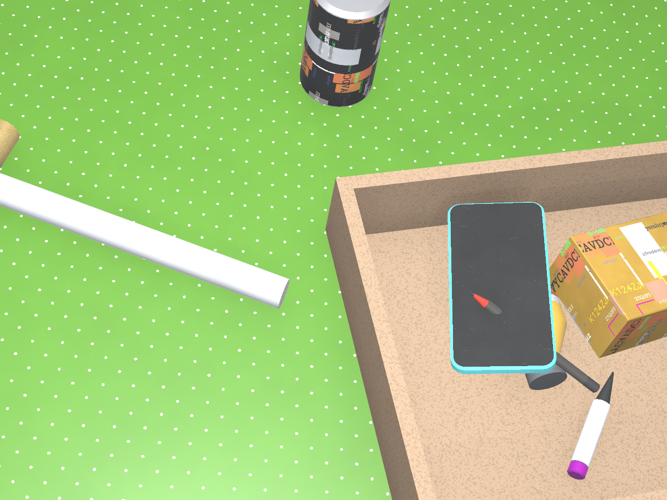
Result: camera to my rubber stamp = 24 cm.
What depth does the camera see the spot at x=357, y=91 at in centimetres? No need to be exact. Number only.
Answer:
106
